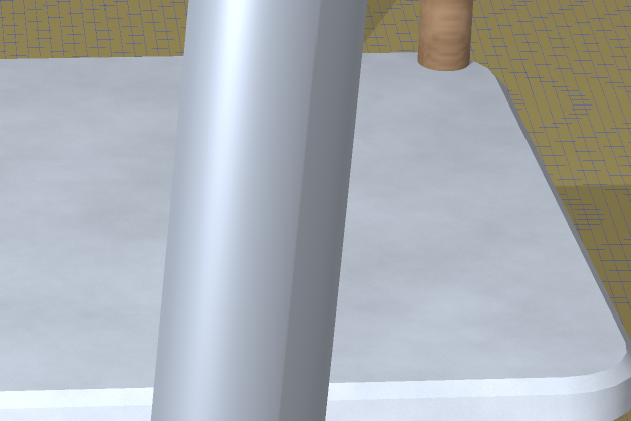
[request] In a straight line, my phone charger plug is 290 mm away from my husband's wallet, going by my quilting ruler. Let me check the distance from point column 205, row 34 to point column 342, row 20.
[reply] Approximately 33 mm.
